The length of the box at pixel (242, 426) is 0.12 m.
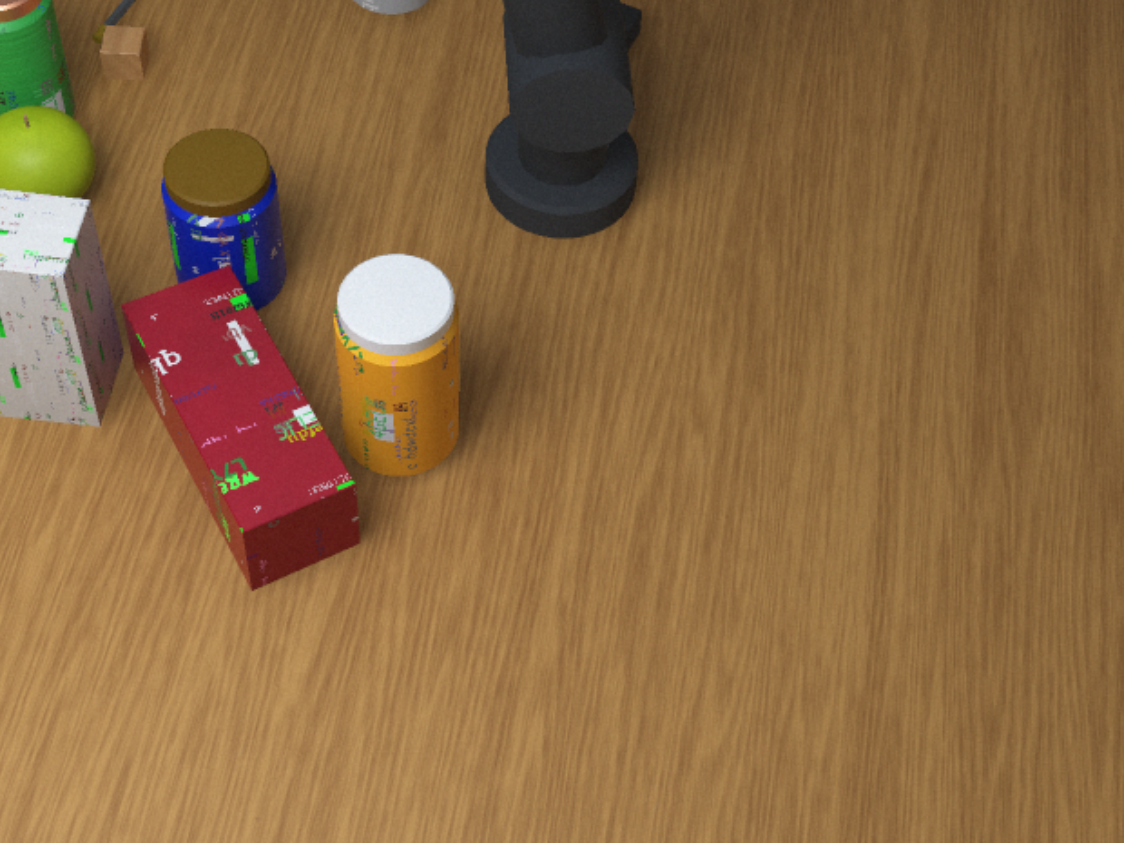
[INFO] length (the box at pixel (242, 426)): 0.12 m
